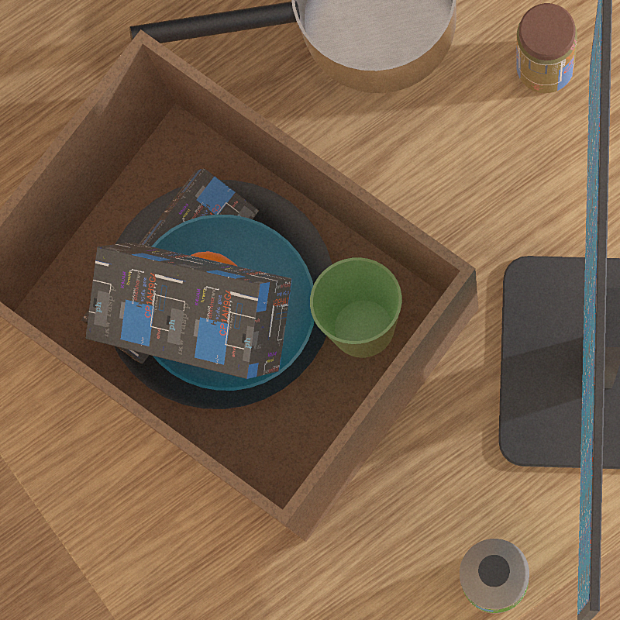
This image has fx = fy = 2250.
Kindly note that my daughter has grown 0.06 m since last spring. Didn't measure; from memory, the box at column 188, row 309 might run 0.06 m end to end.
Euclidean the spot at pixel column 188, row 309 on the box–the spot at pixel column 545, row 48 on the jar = 0.46 m
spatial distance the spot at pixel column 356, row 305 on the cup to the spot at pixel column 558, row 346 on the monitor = 0.21 m
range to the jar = 2.25 m
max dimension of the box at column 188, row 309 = 0.19 m
